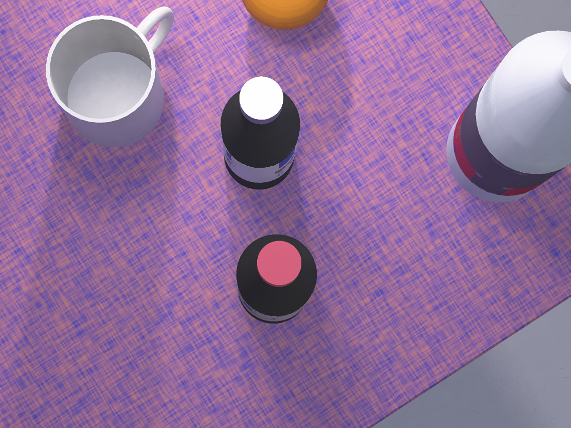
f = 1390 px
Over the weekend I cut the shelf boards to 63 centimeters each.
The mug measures 8.9 centimeters across.
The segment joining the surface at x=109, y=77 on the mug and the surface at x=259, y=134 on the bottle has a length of 23.2 centimeters.
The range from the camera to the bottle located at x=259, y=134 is 100.1 centimeters.
